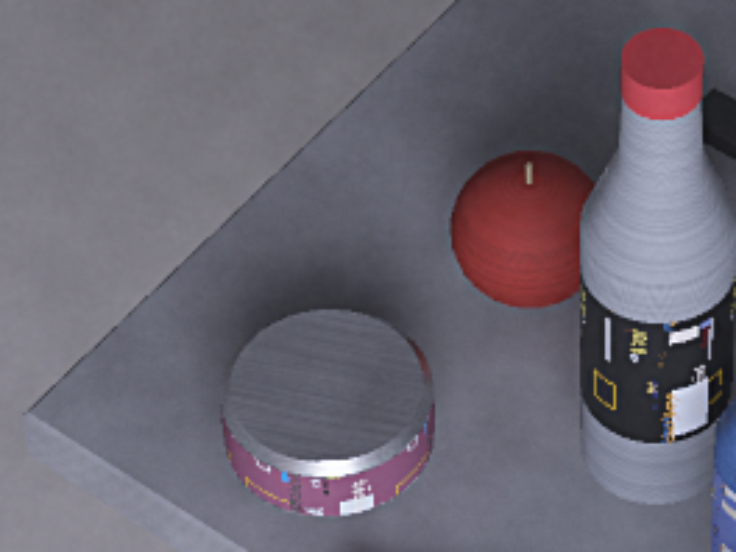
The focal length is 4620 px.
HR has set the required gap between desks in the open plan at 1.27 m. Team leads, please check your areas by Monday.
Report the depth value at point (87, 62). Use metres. ~2.94 m
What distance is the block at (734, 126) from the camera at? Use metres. ~1.95 m
